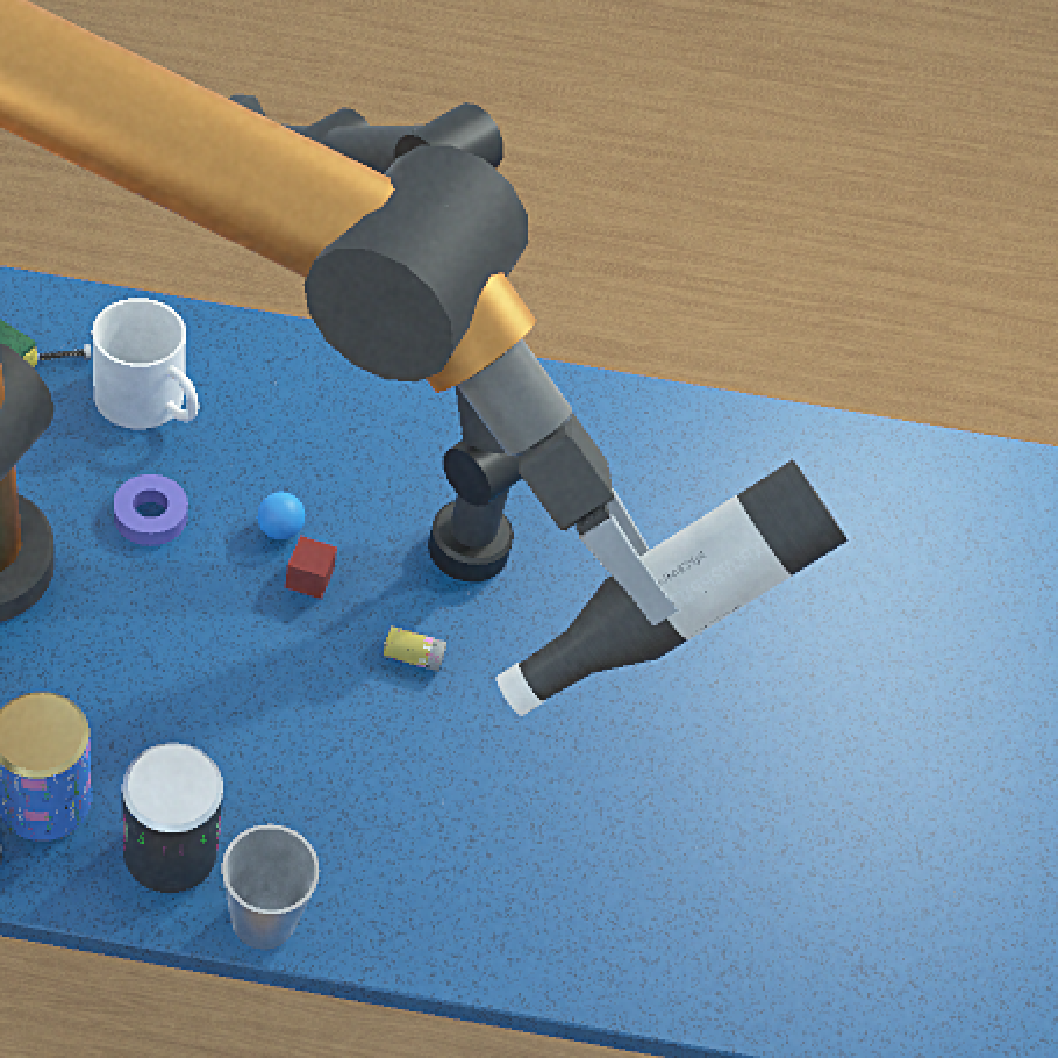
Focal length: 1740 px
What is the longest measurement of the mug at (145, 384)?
Around 0.4 ft

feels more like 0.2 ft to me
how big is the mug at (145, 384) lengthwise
Around 0.4 ft

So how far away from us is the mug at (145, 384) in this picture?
Around 5.2 ft

